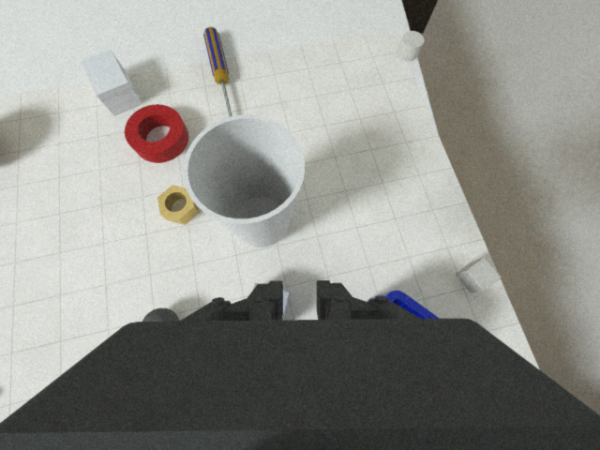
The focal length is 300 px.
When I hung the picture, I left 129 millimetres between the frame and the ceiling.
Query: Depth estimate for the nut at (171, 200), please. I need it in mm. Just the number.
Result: 300
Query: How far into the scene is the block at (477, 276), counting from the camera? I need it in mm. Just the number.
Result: 269
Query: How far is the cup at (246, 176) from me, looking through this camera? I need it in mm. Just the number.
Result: 270
